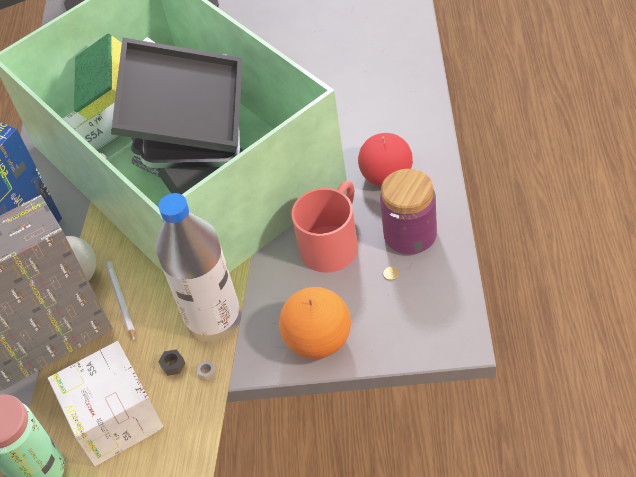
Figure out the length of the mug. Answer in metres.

Around 0.104 m.

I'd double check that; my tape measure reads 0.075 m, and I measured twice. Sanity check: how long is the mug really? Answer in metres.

0.075 m.

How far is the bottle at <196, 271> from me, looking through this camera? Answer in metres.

Around 0.79 m.

